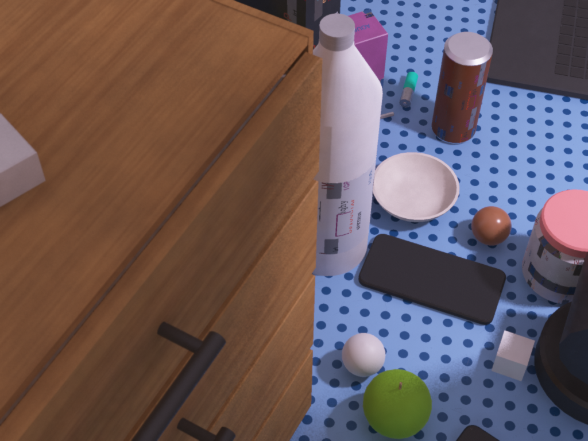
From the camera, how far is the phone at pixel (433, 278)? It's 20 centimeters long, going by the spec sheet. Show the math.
Real span ≈ 20.0 cm, as given
Endpoints: (366, 256), (499, 299)
Span in pixels = √((499 − 366)² + (299 − 256)²) = 140 px
Focal length ≈ 990 px
Distance from the camera = focal length × real span / span in pixels = 990 × 20.0 / 140 = 141.4 cm
